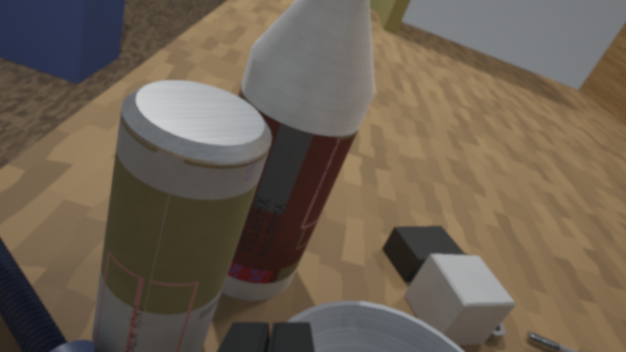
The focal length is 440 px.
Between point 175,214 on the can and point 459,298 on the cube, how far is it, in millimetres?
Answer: The straight-line distance between point 459,298 on the cube and point 175,214 on the can is 191 mm.
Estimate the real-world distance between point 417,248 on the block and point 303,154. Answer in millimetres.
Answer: Measured point to point, point 417,248 on the block and point 303,154 are 155 mm apart.
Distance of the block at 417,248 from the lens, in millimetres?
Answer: The camera sees the block at 417,248 at a depth of 330 mm.
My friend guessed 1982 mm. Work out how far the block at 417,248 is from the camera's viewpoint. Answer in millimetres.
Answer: The depth of the block at 417,248 is 330 mm.
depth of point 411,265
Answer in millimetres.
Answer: The distance between the lens and point 411,265 is 326 mm.
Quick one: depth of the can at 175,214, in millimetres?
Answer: The z-distance from the camera to the can at 175,214 is 150 mm.
